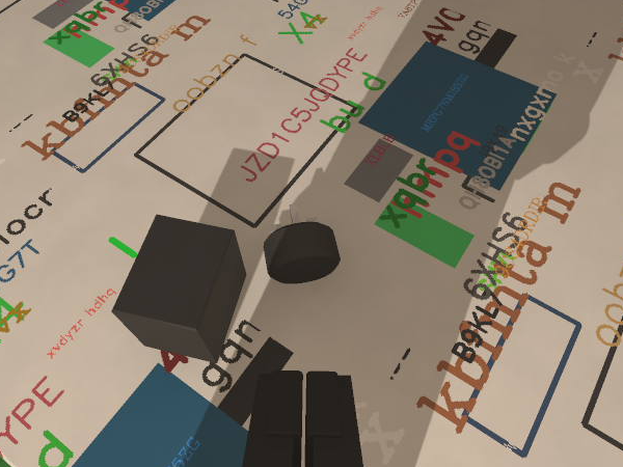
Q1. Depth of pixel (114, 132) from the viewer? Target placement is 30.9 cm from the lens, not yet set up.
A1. 35.5 cm

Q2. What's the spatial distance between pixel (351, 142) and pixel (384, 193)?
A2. 4.8 cm

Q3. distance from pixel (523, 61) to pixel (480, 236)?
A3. 16.7 cm

